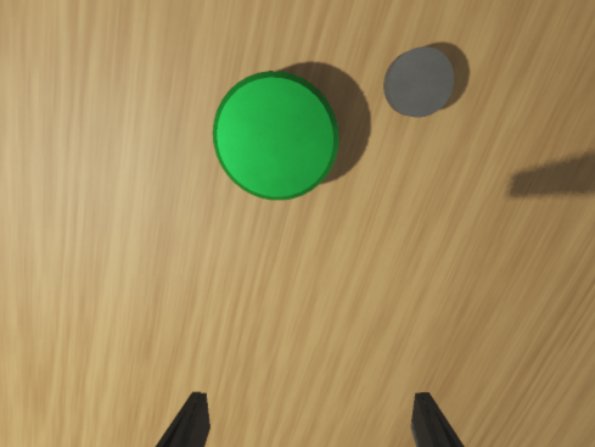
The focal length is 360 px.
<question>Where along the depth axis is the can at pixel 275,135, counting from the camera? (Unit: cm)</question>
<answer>24.4</answer>
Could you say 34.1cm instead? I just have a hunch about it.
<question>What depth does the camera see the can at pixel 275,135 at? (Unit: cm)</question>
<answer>24.4</answer>
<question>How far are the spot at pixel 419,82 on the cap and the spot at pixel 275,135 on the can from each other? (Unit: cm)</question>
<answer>10.3</answer>
